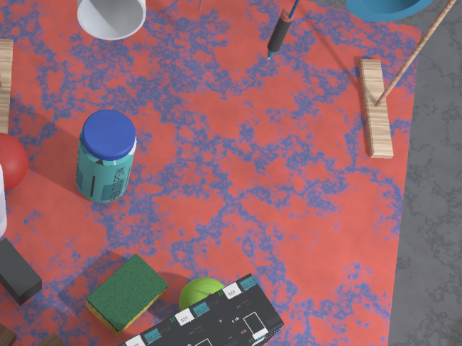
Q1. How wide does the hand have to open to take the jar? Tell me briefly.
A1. Something like 6.6 centimeters.

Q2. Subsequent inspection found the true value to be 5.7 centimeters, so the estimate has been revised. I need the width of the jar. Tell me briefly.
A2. 5.7 centimeters wide.

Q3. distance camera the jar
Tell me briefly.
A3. 82.9 centimeters.

